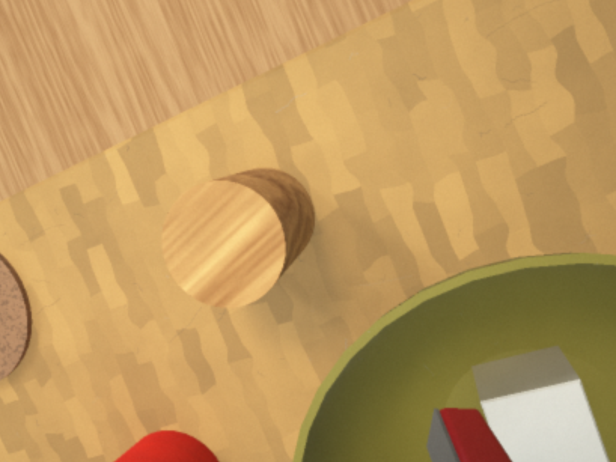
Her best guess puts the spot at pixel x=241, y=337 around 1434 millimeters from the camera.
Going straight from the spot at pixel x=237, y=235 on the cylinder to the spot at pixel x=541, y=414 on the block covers 126 millimeters.
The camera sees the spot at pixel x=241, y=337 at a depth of 276 millimeters.
